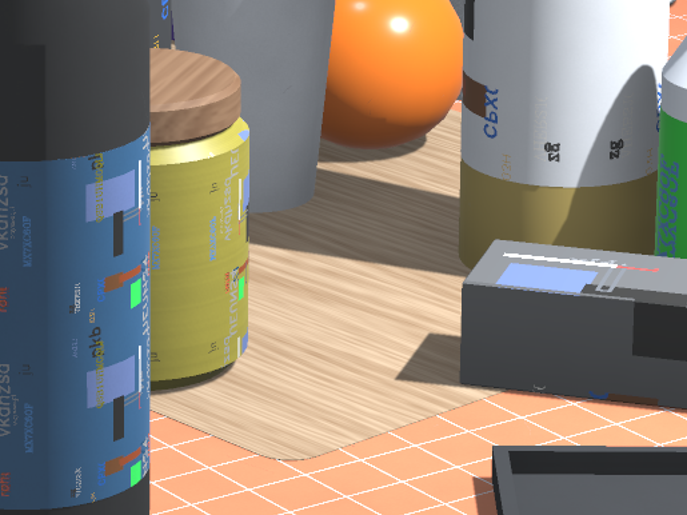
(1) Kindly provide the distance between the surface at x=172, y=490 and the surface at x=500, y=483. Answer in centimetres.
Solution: approx. 11 cm
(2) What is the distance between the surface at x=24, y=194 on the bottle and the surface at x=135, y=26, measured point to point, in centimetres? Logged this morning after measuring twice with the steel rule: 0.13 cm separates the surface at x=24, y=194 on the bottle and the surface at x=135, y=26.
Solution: About 6 cm, going by the photo. Is 0.13 cm a typo?
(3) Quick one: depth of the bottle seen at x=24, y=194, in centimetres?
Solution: approx. 127 cm
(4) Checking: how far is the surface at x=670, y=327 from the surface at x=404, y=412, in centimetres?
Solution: approx. 10 cm
